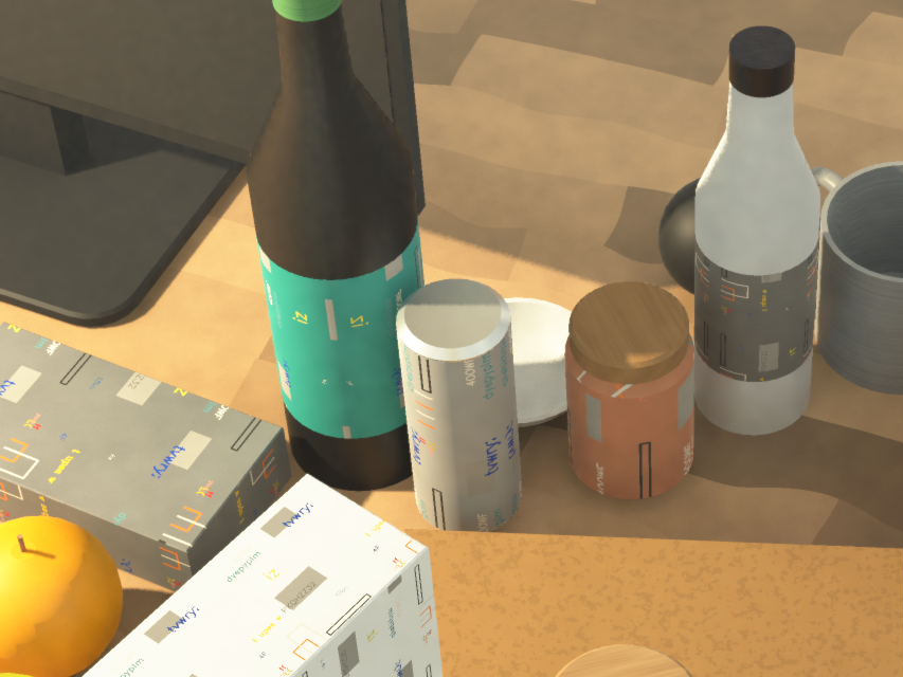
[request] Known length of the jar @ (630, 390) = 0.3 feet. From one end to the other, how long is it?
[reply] 0.3 feet end to end.
